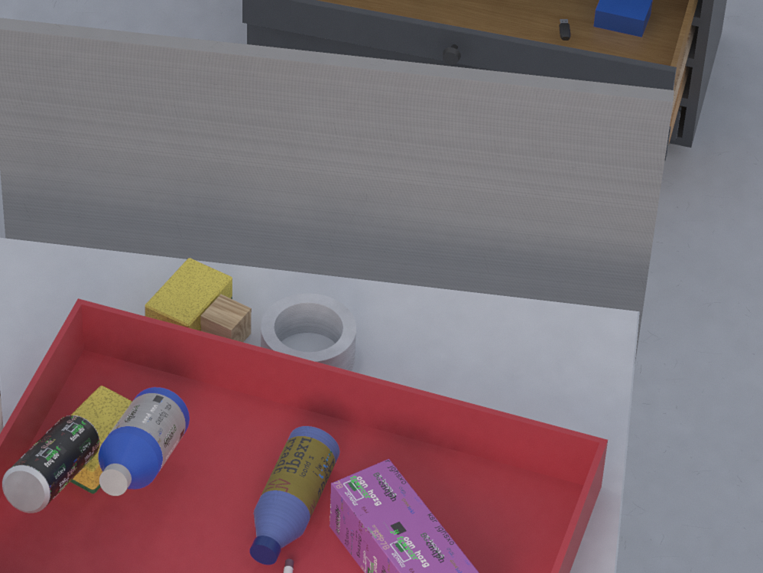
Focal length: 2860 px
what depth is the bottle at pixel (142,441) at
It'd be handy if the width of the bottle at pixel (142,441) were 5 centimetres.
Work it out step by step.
Real size ≈ 6.4 cm
Endpoints: (115, 425), (166, 461)
Size in the image = sqrt((166 - 115)^2 + (461 - 425)^2) = 62 px
Depth = focal length * real size / size in the image = 2860 * 6.4 / 62 = 295.2 cm
